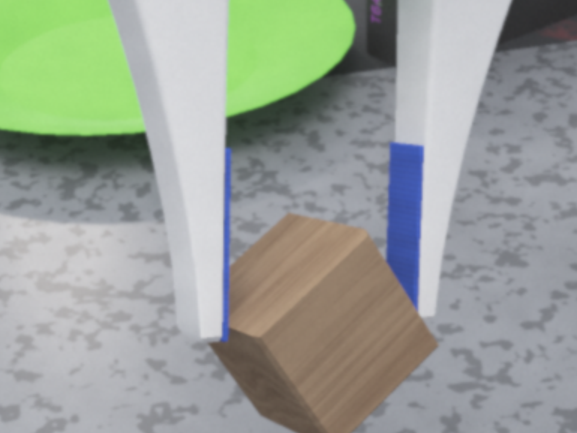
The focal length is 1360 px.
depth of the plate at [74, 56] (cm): 68
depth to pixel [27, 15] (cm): 71
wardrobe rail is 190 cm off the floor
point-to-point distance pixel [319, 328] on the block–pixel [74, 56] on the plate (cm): 48
